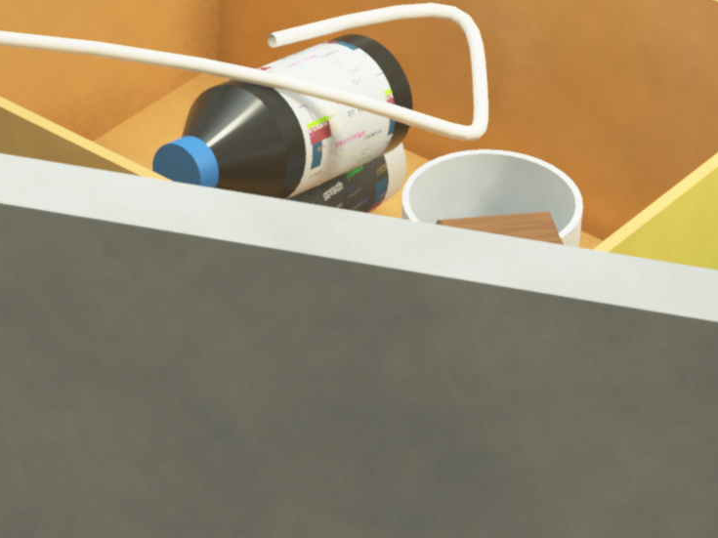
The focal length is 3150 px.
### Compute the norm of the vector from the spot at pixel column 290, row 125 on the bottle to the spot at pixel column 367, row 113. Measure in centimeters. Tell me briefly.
5.7 cm or so.

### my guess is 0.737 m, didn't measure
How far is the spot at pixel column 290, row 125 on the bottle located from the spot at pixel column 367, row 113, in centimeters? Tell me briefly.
About 5.7 cm, straight-line.

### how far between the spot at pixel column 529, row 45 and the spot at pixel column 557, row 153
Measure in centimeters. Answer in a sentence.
That's roughly 6.1 cm.

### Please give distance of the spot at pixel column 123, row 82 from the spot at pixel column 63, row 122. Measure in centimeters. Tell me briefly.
About 4.8 cm.

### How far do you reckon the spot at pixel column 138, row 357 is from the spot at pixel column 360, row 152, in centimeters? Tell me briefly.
About 78.3 cm.

